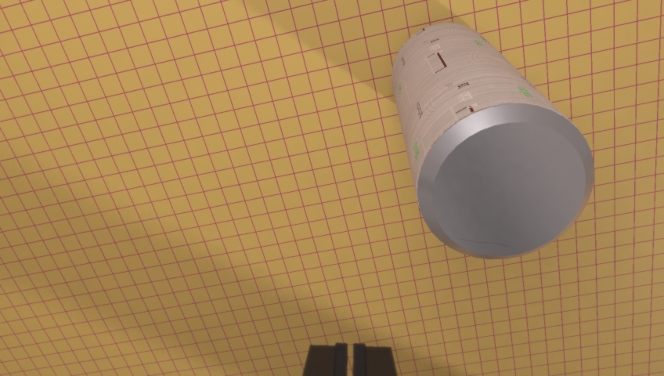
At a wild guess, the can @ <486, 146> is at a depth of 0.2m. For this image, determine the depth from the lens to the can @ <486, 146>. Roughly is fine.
0.16m.
